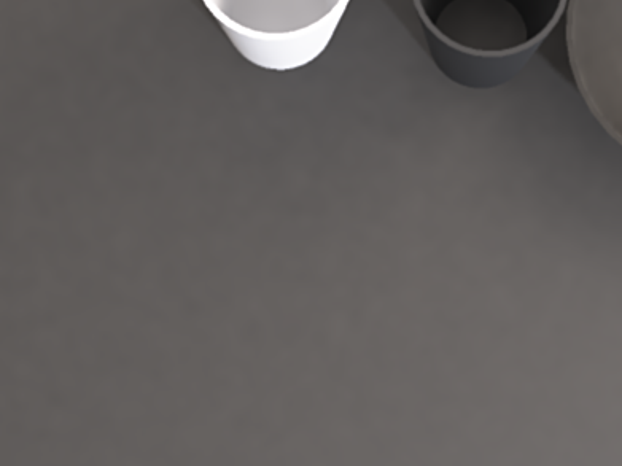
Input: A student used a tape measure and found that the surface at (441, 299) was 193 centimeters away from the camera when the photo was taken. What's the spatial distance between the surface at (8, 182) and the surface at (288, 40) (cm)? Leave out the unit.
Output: 25
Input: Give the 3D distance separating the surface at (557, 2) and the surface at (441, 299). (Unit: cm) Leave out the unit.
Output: 24
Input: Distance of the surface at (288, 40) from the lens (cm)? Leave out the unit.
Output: 185
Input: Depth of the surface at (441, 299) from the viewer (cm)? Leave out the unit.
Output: 193
